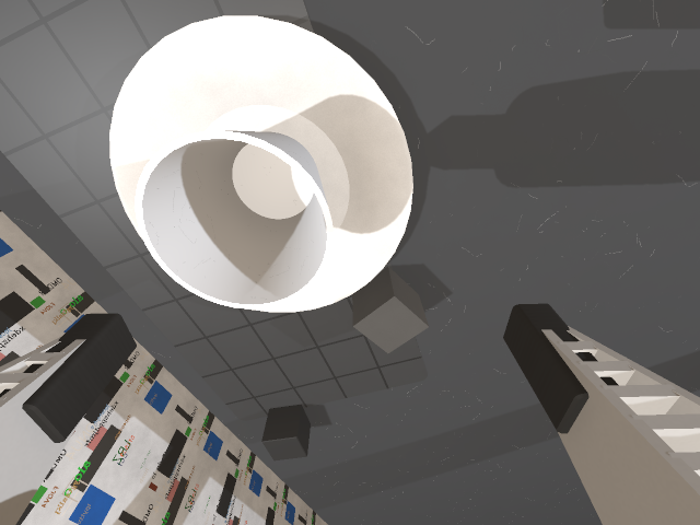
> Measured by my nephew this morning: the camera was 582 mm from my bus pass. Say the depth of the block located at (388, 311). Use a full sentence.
The camera depth at the block located at (388, 311) is 232 mm.
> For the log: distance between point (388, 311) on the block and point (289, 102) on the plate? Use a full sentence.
The vector from point (388, 311) on the block to point (289, 102) on the plate has a length of 155 mm.
